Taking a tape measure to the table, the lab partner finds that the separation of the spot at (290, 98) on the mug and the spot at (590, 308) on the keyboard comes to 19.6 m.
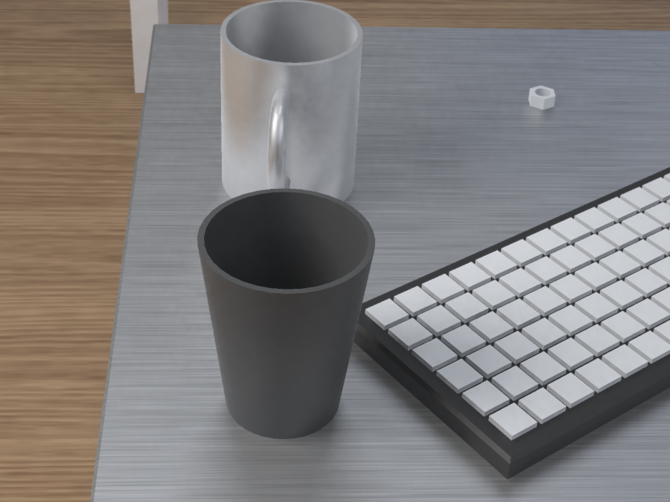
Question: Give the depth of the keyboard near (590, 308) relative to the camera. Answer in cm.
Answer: 68.3 cm

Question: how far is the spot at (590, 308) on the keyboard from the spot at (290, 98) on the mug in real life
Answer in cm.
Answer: I think there's been a mix-up: it looks like 19.6 cm, not 19.6 m.

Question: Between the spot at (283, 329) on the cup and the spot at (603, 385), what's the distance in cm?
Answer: 16.9 cm

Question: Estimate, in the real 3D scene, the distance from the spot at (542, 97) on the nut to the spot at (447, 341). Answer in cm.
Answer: 27.6 cm

